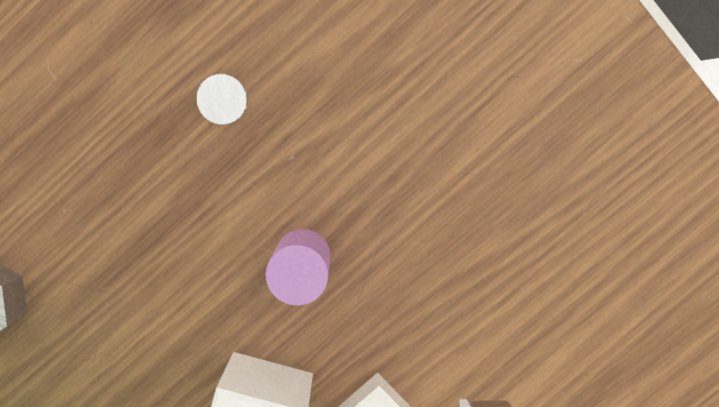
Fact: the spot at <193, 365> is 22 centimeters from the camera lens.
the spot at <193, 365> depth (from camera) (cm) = 22
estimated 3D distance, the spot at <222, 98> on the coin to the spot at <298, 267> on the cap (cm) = 7
